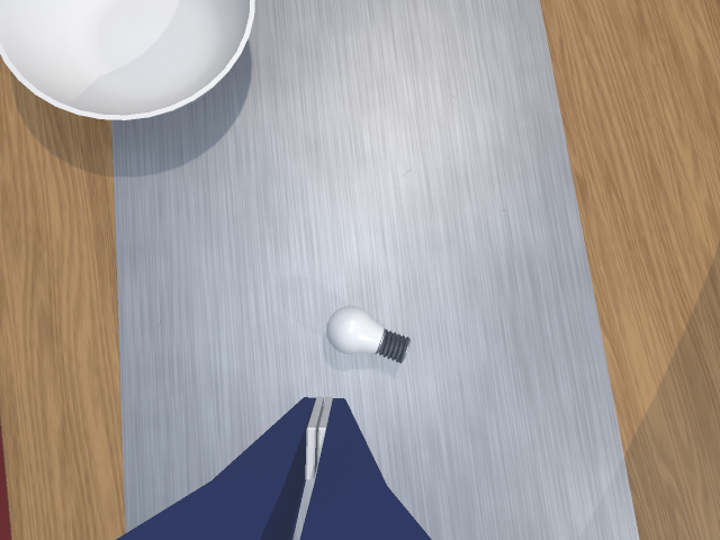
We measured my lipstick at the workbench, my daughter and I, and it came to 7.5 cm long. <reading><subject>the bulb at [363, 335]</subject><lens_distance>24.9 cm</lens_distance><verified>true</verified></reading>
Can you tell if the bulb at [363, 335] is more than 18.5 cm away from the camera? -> yes
